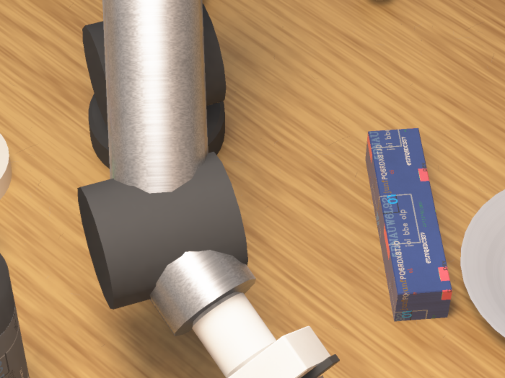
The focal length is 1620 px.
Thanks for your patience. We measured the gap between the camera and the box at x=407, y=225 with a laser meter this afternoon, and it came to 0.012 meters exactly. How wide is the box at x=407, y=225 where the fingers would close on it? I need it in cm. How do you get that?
0.012 meters can't be right, so I'll go by the picture.
Distance ~ 138.3 cm
Edges: (378, 229), (436, 219)
Apparent span = sqrt((436 - 378)**2 + (229 - 219)**2) = 59 px
Real span = distance * apparent span / focal length = 138.3 * 59 / 1620 = 5.0 cm
